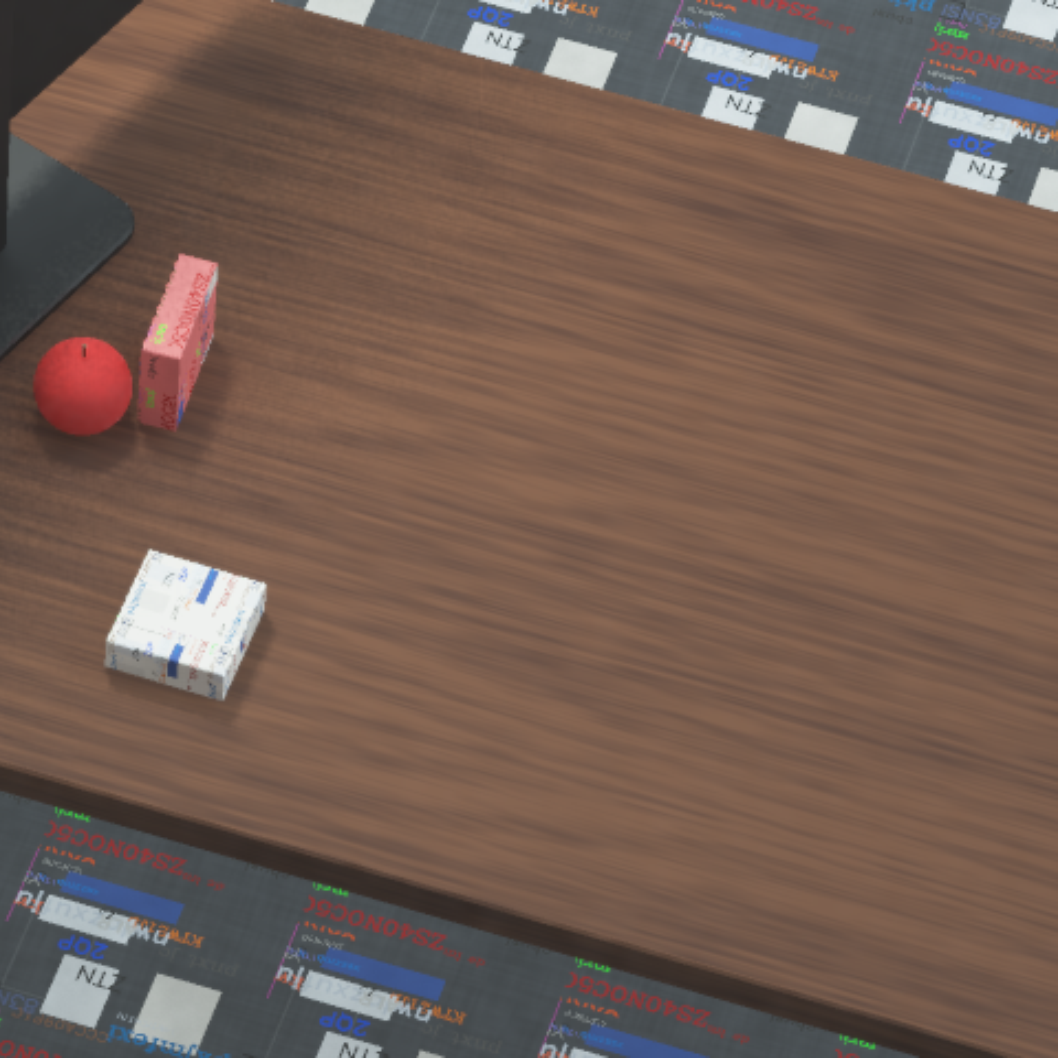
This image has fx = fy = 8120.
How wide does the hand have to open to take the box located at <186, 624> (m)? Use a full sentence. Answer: For the box located at <186, 624>, the width is 0.08 metres.
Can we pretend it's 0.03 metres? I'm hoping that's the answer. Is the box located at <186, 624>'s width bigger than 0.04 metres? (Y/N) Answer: Y
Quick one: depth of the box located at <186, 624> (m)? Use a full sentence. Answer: The camera sees the box located at <186, 624> at a depth of 5.03 metres.
